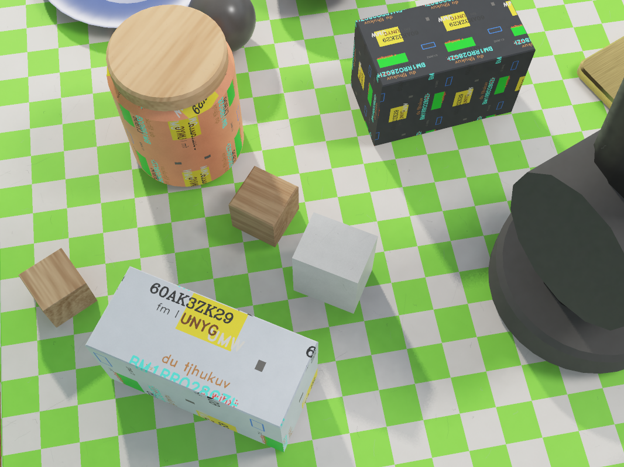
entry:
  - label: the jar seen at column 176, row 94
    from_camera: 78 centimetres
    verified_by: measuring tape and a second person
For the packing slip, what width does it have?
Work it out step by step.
Distance from the camera ≈ 78.0 cm (given)
Endpoints: (120, 116), (235, 74)
Apparent span = √((235 − 120)² + (116 − 74)²) = 122 px
Focal length ≈ 830 px
True span = distance from the camera × apparent span / focal length = 78.0 × 122 / 830 = 11.5 cm
